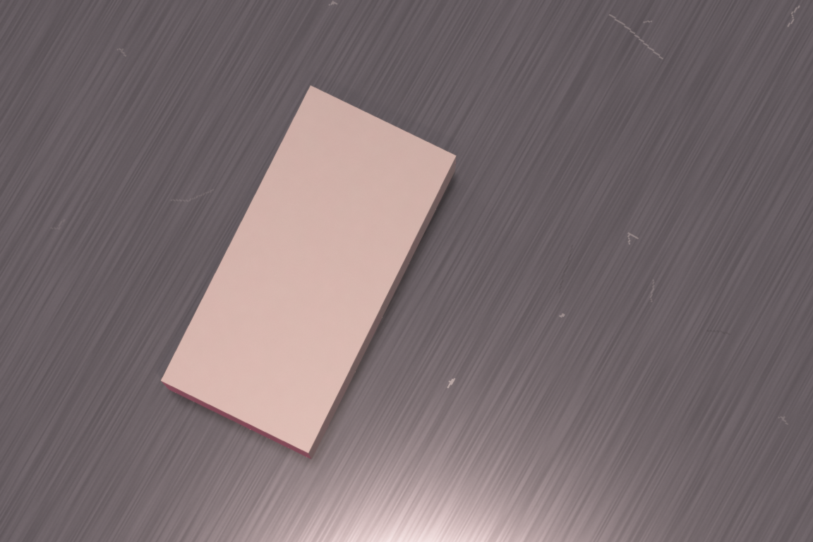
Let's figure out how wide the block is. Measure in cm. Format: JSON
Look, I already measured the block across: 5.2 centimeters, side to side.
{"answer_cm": 5.2}

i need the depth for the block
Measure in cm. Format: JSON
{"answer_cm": 85.5}

